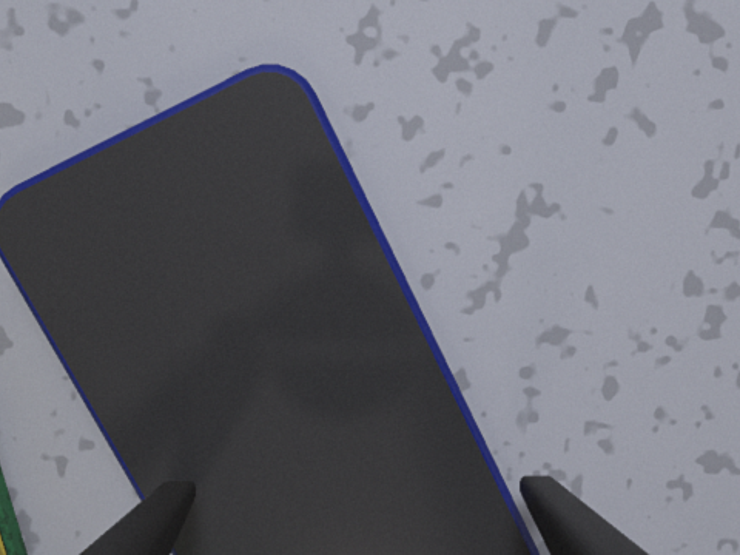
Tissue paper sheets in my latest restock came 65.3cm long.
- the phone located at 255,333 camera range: 13cm
